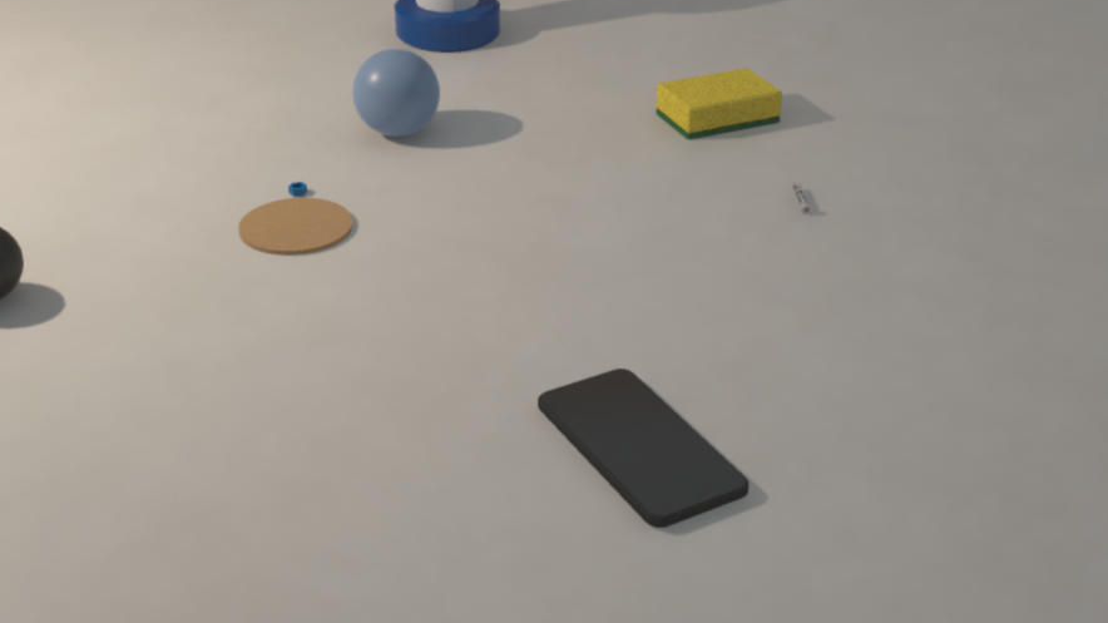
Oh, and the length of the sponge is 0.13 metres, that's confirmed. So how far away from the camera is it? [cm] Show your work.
True size = 13.0 cm, as given
Endpoints: (657, 114), (781, 92)
Apparent size = √((781 − 657)² + (114 − 92)²) = 126 px
Focal length ≈ 1500 px
Distance = focal length × true size / apparent size = 1500 × 13.0 / 126 = 154.8 cm
